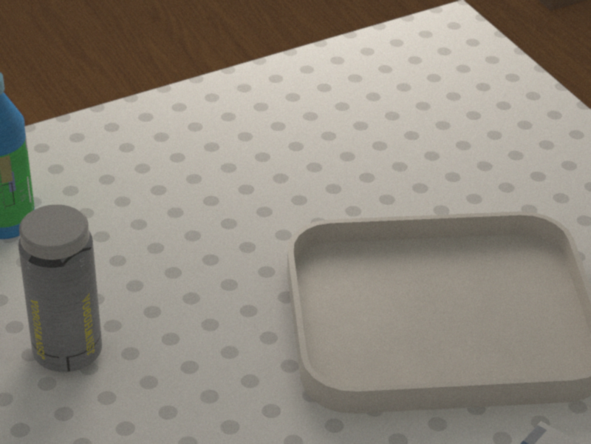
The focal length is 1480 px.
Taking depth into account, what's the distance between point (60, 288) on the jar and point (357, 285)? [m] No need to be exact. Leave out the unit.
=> 0.3
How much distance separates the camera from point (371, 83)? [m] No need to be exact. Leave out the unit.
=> 1.7
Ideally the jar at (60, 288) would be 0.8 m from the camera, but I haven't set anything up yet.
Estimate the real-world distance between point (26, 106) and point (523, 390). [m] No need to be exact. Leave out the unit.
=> 1.6
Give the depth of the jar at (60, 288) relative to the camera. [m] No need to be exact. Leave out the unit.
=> 1.2
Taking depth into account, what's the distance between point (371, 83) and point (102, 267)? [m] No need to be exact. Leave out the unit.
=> 0.4
